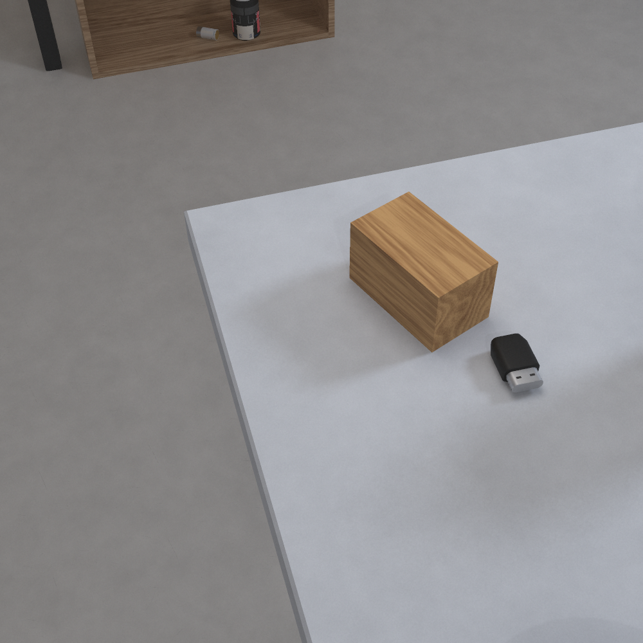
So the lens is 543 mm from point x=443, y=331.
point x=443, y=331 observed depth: 543 mm
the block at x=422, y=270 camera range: 530 mm
